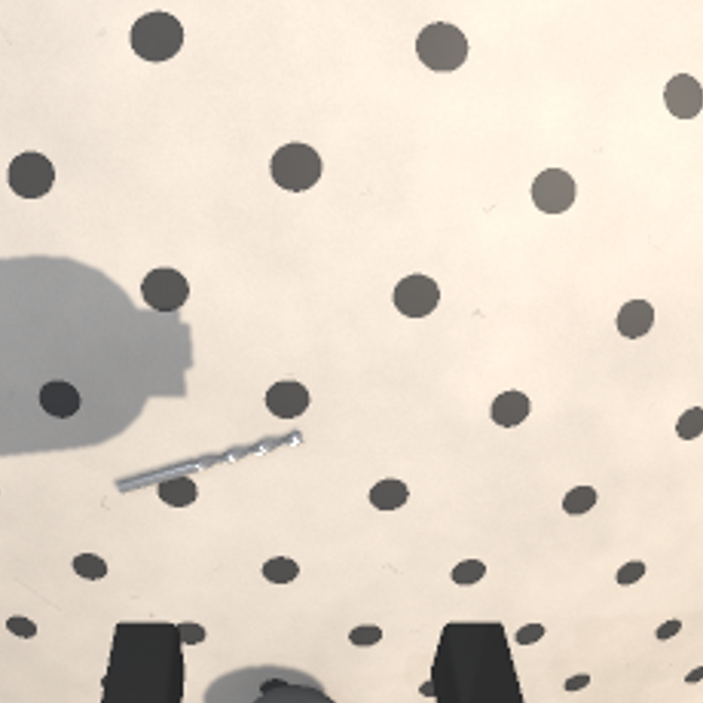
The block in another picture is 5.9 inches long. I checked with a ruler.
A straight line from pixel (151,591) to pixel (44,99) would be 6.2 inches long.
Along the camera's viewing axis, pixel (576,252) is 7.1 inches out.
